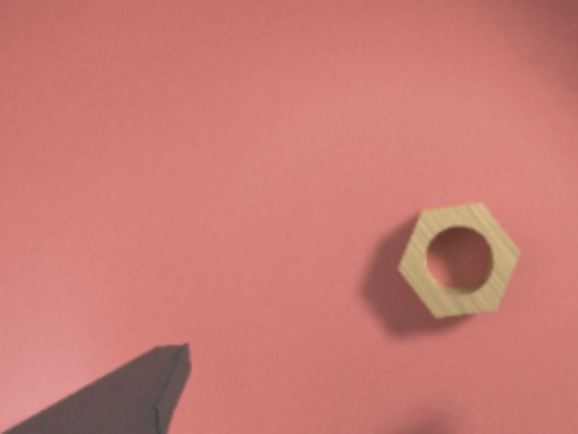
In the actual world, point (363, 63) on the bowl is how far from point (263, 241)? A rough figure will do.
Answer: ~0.03m
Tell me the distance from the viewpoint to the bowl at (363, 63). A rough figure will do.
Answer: ~0.15m
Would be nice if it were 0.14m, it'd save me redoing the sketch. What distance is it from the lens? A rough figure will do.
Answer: ~0.15m
